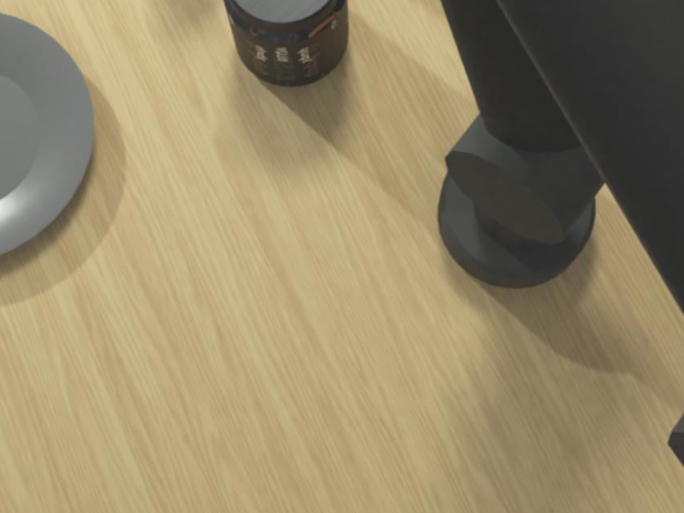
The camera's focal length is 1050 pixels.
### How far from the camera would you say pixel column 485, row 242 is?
74.1 cm

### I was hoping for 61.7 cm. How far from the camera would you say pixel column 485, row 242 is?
74.1 cm

